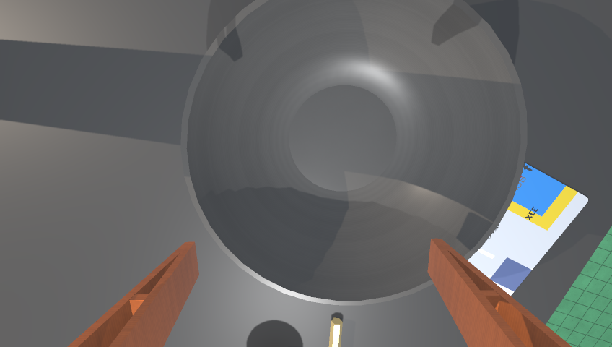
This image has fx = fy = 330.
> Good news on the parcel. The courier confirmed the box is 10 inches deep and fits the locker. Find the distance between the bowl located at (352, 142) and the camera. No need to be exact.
8 inches
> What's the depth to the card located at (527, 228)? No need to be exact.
9 inches
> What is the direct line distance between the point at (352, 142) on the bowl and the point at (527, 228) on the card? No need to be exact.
5 inches
